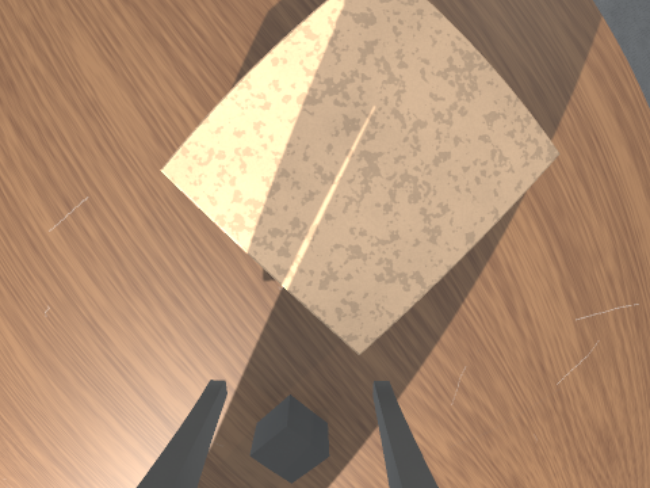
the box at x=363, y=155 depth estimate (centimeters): 11.7
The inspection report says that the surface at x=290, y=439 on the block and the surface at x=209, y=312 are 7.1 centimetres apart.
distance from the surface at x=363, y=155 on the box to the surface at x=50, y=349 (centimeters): 20.1
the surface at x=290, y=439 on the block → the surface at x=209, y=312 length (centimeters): 7.1
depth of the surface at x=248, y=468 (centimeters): 19.2
